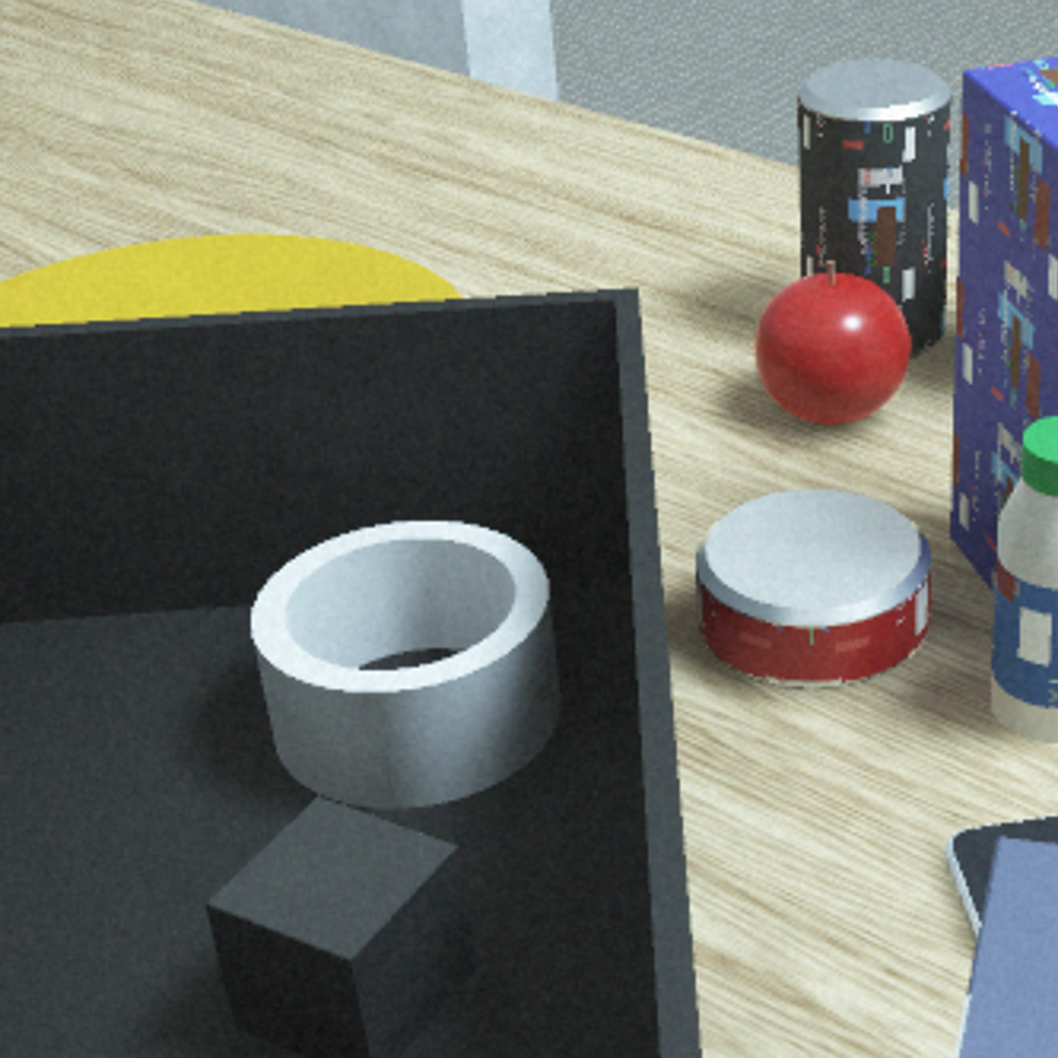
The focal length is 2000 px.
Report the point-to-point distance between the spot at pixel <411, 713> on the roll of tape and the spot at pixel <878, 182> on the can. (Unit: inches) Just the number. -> 13.3
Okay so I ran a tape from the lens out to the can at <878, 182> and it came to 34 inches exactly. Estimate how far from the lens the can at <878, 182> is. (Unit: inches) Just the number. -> 34
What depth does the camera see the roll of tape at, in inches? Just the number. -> 25.2
